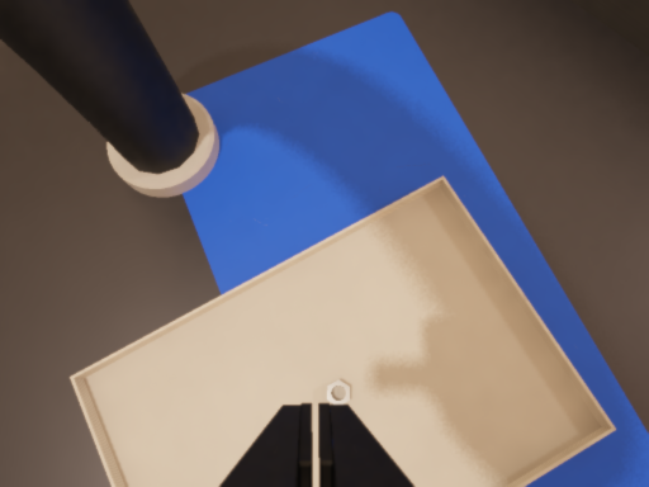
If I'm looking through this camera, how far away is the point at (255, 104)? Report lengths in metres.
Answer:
0.455
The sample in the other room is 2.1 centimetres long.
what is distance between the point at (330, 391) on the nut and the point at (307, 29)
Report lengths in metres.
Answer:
0.32
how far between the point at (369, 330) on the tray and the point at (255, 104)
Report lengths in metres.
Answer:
0.219
